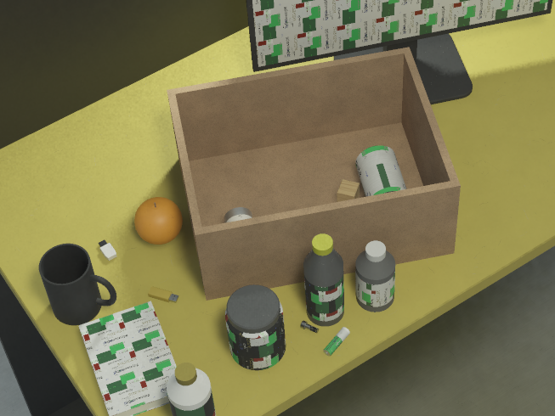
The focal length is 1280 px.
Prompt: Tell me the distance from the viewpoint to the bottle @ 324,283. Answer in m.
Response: About 1.87 metres.

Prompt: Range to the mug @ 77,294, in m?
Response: About 1.92 metres.

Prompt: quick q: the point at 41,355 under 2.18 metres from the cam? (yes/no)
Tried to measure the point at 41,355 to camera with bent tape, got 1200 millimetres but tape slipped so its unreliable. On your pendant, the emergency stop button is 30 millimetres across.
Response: No.

